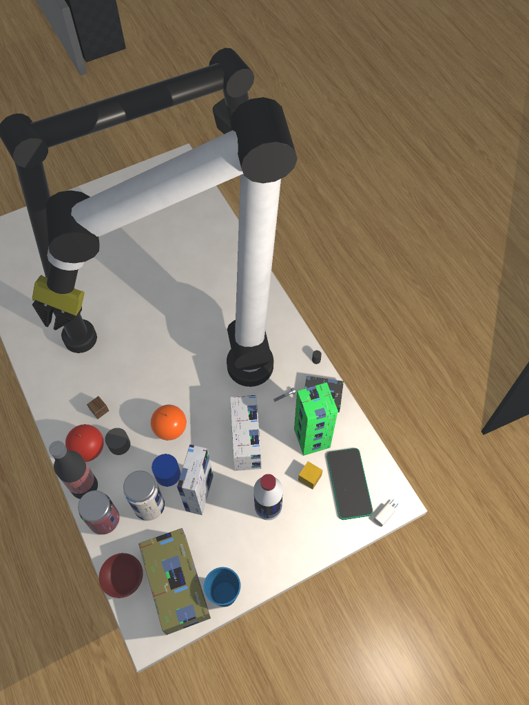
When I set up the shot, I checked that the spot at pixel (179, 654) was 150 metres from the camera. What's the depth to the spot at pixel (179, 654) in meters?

It looks closer to 1.98 metres, so I'd double-check that 150 metres.

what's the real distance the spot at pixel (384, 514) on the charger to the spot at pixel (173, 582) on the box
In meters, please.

0.46 metres.

